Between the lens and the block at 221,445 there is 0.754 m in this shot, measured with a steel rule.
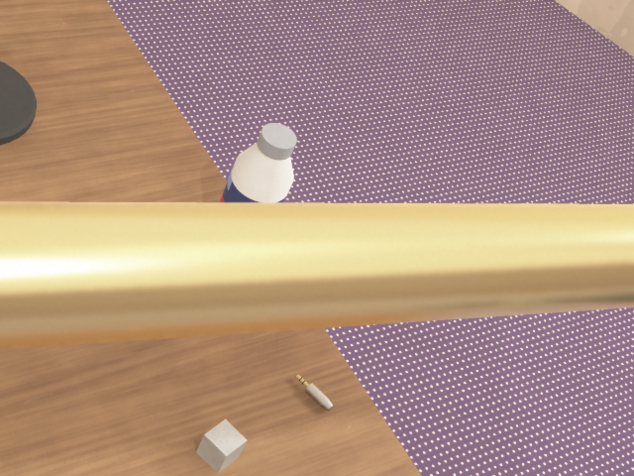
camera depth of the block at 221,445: 0.754 m
